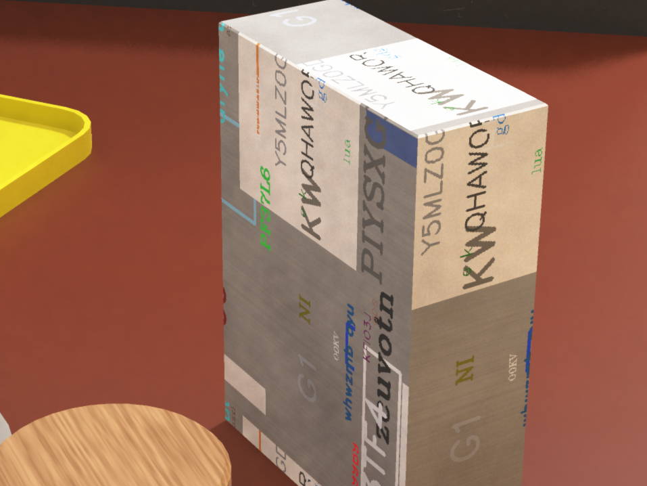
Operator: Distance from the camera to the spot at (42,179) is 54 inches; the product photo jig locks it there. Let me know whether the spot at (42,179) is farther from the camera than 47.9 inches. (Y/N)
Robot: Y.
